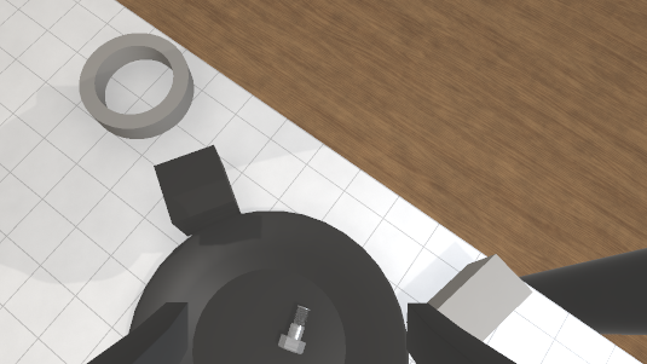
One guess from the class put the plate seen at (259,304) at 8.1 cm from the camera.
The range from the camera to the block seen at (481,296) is 33.9 cm.
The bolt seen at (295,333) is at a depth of 36 cm.
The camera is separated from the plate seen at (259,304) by 38 cm.
